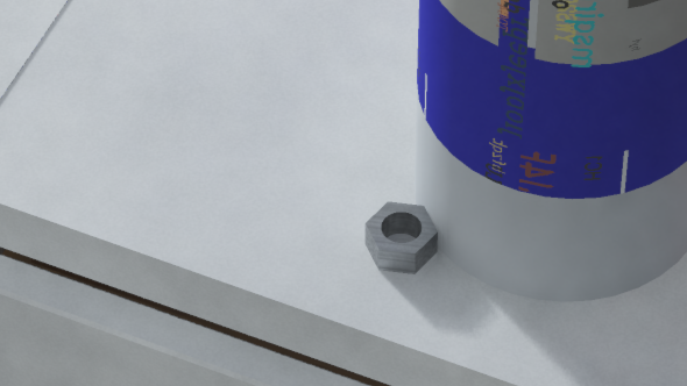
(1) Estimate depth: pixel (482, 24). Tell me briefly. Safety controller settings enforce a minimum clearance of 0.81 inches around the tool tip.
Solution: Around 36 inches.
